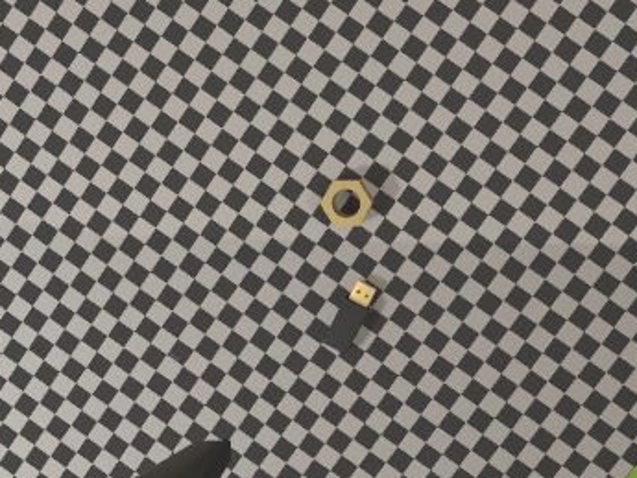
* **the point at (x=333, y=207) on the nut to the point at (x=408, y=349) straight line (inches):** 4
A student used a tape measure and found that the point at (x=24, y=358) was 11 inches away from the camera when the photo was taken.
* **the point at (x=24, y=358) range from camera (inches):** 11
